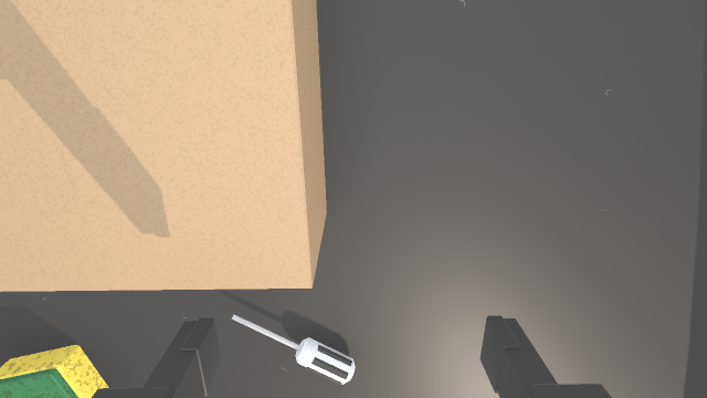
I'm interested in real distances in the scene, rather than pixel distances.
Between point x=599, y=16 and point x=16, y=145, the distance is 27 cm.
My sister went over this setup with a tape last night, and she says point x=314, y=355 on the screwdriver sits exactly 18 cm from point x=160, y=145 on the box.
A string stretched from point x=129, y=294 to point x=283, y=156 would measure 19.7 cm.
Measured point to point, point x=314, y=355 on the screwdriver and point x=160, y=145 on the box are 18 cm apart.
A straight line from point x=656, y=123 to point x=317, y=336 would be 25.3 cm long.
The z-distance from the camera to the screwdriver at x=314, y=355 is 24.6 cm.
